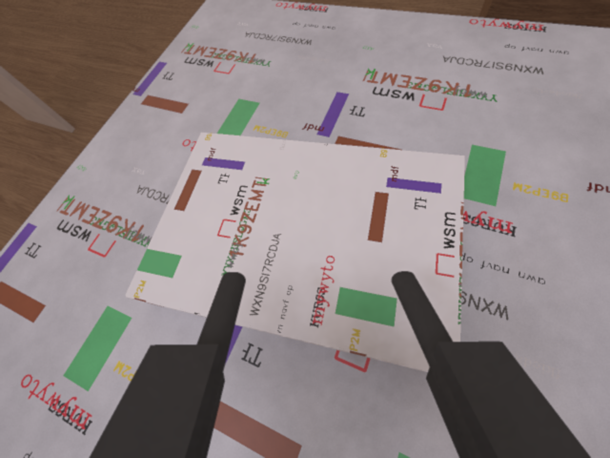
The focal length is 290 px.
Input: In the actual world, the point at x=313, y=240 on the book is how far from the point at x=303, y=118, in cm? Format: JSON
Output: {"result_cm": 15.6}
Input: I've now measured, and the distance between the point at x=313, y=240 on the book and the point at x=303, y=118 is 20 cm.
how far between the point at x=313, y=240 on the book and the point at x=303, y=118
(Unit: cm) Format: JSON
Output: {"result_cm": 20}
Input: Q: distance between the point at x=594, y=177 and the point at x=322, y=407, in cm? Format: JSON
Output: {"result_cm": 36}
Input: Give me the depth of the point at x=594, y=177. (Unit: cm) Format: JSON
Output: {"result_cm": 30.1}
